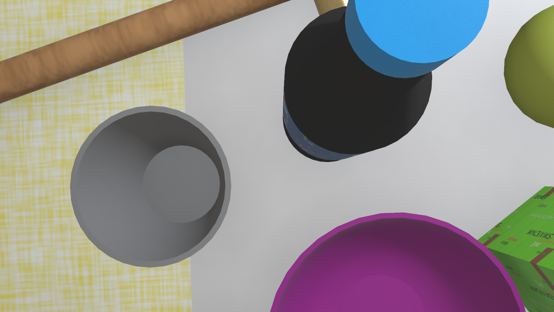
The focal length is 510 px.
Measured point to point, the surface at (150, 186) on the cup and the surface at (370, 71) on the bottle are 23.5 cm apart.
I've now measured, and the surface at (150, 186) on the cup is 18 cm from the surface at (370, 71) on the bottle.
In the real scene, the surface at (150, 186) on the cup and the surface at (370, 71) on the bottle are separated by 18 cm, point to point.
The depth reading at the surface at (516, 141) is 26.2 cm.
